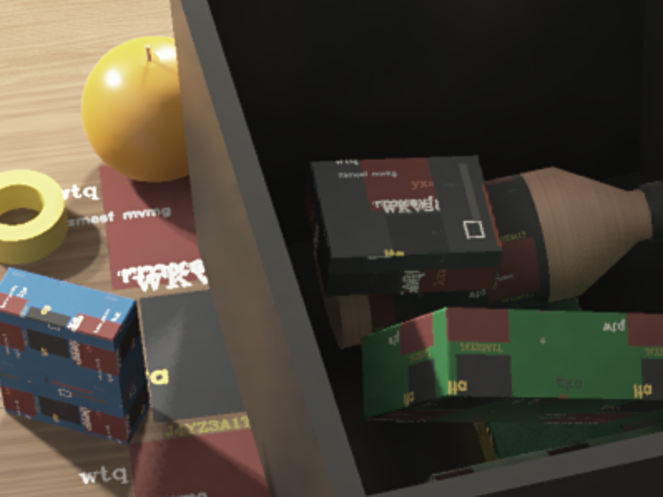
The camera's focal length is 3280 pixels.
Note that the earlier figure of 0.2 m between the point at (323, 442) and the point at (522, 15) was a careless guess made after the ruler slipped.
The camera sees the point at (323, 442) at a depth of 1.41 m.
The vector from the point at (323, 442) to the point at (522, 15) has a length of 0.38 m.
